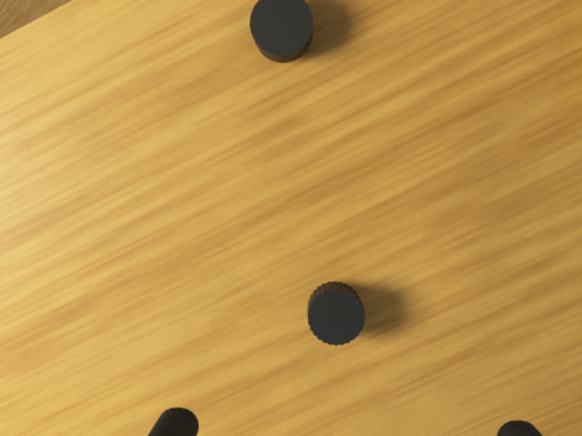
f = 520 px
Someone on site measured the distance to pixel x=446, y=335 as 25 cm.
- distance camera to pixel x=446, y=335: 25 cm
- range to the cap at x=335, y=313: 23.3 cm
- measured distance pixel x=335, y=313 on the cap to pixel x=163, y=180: 10.3 cm
